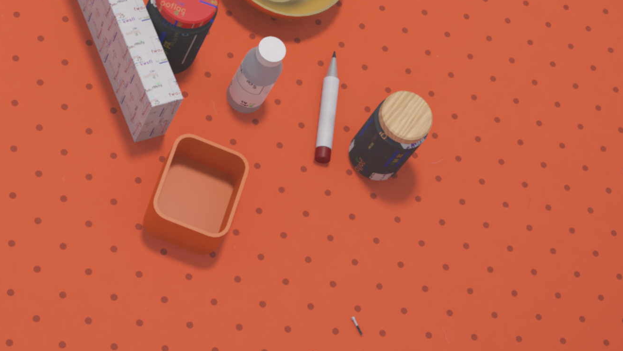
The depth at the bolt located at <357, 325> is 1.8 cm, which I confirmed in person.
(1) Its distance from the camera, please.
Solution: About 1.8 meters, going by the photo. Is 1.8 cm a typo?
